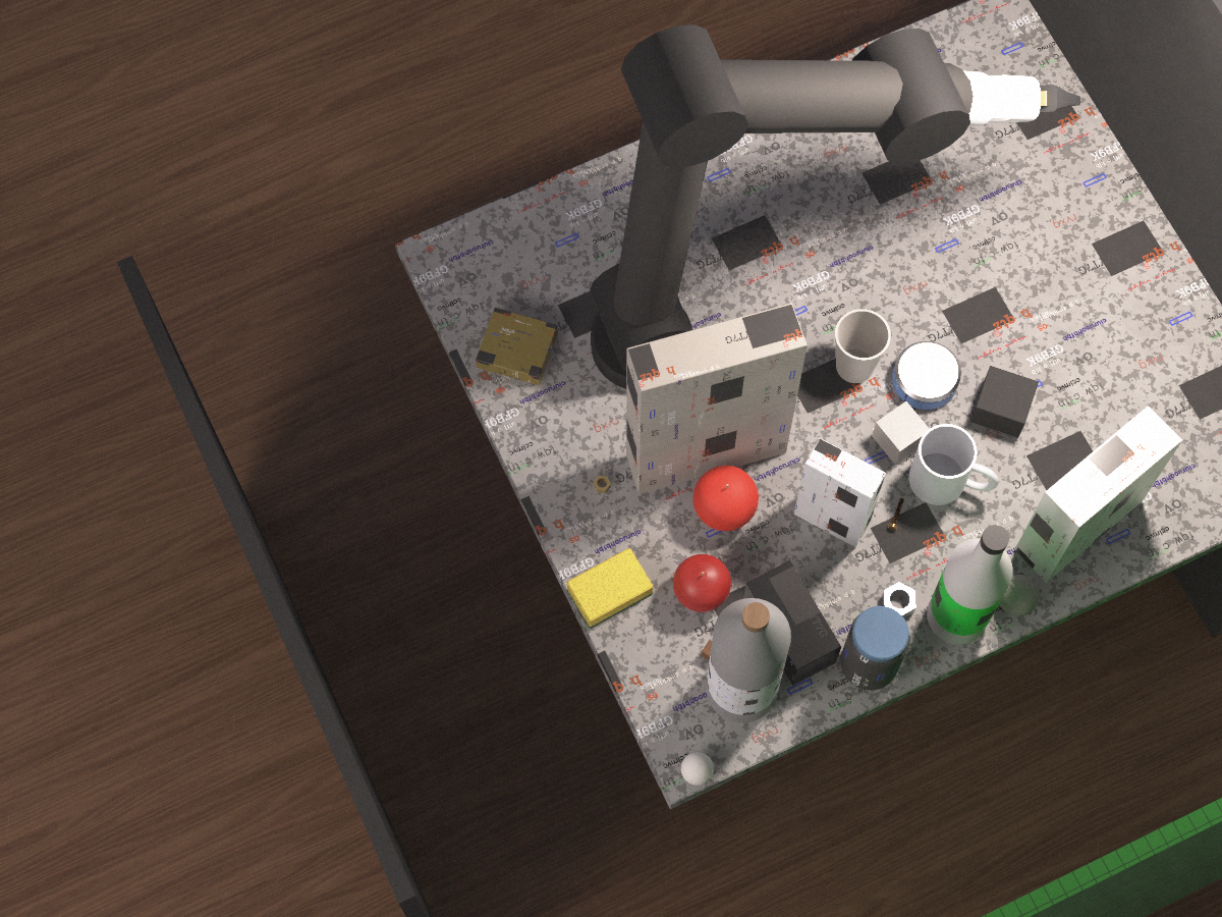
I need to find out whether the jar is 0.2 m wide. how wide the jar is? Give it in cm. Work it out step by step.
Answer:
Distance ≈ 258.5 cm
Edges: (847, 635), (901, 659)
Apparent size = √((901 - 847)² + (659 - 635)²) = 59 px
Focal length ≈ 2200 px
Physical size = distance · apparent size / focal length = 258.5 · 59 / 2200 = 6.9 cm
